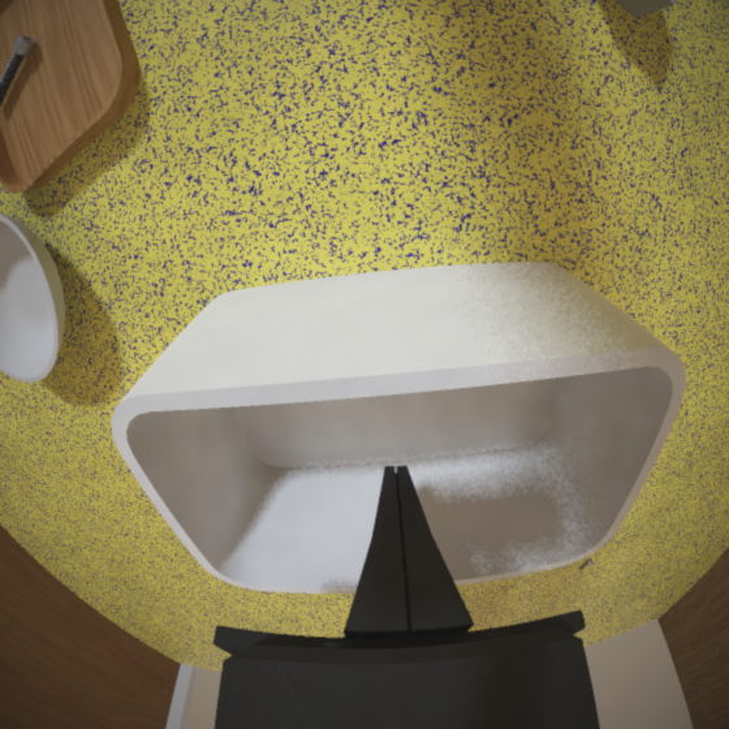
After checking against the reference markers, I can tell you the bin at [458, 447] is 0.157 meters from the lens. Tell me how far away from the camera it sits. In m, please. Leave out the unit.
0.157

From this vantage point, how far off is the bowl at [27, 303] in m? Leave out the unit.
0.121

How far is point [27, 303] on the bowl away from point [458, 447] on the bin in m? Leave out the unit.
0.21

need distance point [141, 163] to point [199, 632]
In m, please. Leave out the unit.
0.466

